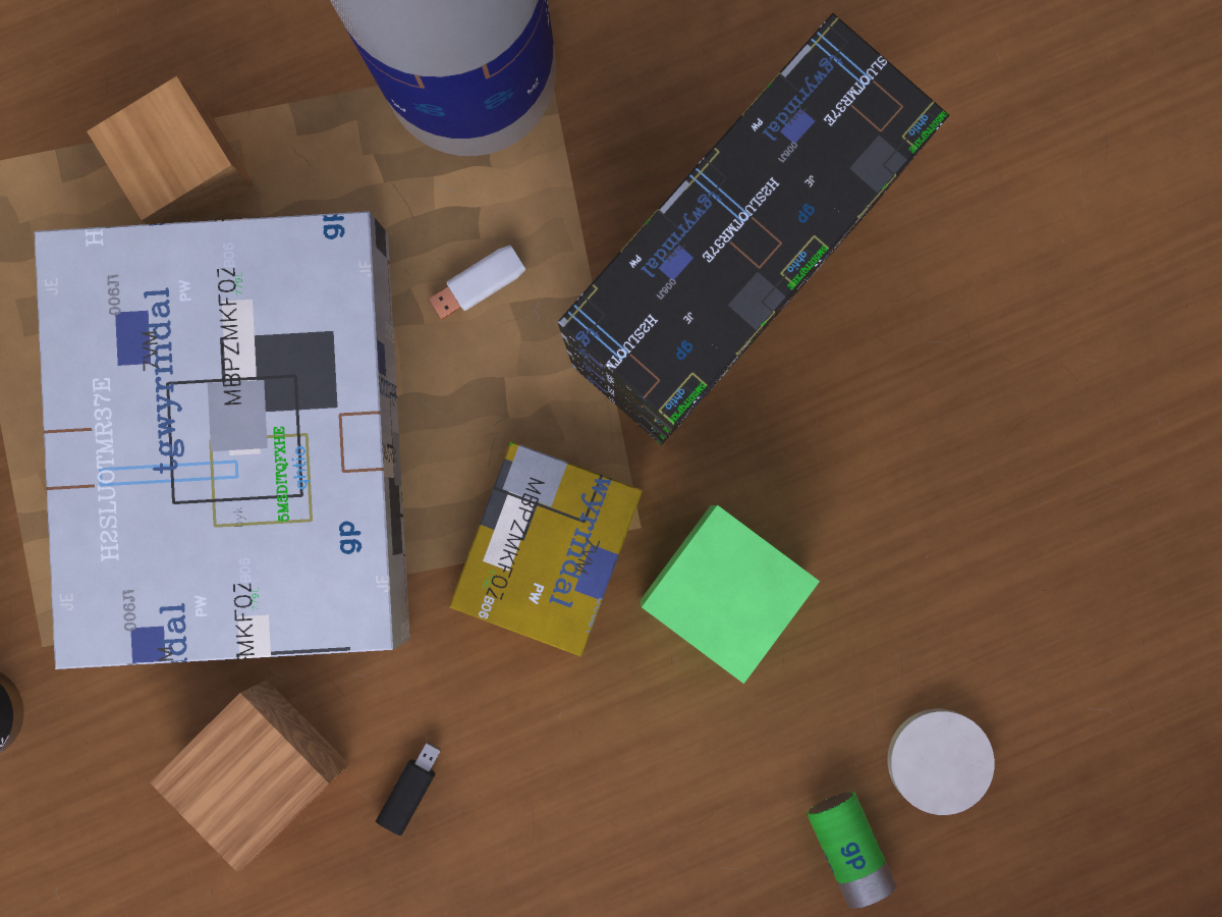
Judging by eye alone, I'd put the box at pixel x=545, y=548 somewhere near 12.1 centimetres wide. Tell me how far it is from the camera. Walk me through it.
Actual span ≈ 6.8 cm
Edges: (479, 524), (611, 573)
Span in the image = sqrt((611 - 479)^2 + (573 - 524)^2) = 141 px
Focal length ≈ 1670 px
Depth = focal length * actual span / span in the image = 1670 * 6.8 / 141 = 80.5 cm
